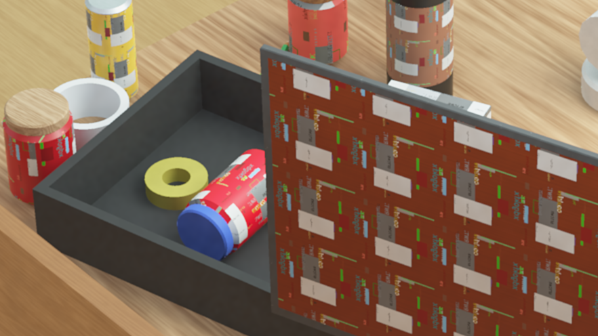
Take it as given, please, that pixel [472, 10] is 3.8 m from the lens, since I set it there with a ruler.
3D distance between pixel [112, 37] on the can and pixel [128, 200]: 0.2 m
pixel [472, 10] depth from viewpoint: 3.8 m
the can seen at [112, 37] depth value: 3.61 m
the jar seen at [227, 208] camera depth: 3.41 m
